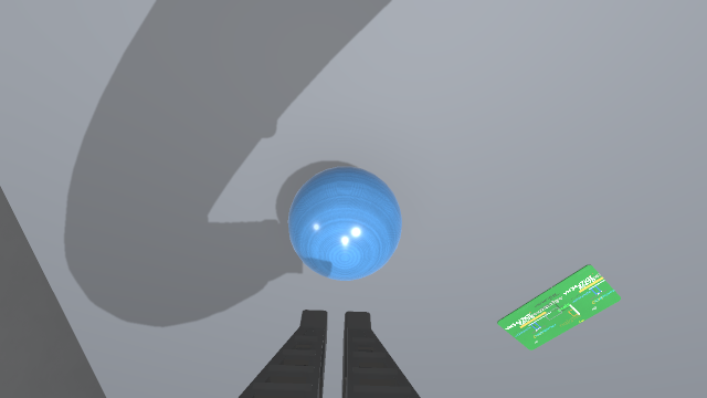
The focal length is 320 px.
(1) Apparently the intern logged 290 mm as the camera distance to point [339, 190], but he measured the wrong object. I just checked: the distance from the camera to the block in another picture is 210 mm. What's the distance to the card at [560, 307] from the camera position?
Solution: Approximately 260 mm.
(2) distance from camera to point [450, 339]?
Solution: Approximately 278 mm.
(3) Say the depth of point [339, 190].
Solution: Approximately 155 mm.
